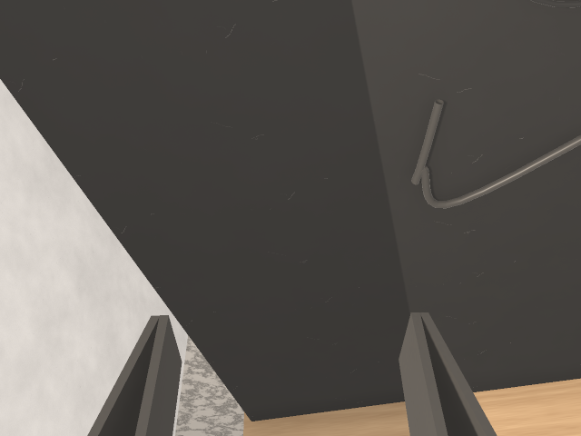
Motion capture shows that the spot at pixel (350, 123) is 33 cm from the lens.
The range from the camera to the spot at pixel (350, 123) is 33 cm.
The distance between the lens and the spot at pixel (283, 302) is 46 cm.
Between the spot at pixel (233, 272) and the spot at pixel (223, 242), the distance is 4 cm.
